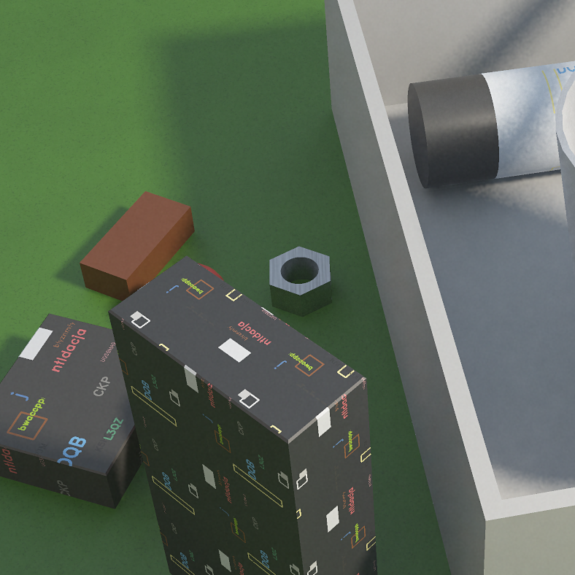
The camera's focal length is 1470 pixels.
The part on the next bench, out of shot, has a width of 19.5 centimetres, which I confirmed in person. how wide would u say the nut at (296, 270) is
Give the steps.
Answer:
Depth ≈ 77.4 cm
Opposite edges: (269, 283), (330, 280)
Size in the image = √((330 − 269)² + (283 − 280)²) = 61 px
True size = depth × size in the image ÷ focal length = 77.4 × 61 ÷ 1470 = 3.2 cm
